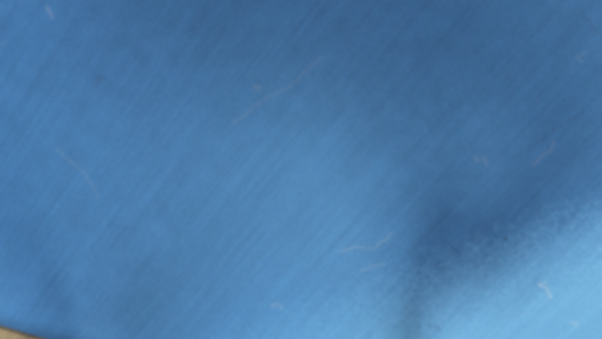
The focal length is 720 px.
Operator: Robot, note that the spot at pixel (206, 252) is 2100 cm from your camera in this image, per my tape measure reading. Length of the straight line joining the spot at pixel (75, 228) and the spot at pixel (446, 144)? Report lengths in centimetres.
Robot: About 8.2 cm
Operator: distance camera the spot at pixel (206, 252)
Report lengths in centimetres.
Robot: It looks closer to 15.6 cm, so I'd double-check that 2100 cm.
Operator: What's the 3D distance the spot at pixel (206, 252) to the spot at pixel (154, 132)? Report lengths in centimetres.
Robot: About 2.9 cm
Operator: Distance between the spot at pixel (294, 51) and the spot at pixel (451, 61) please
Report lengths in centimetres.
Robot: About 3 cm
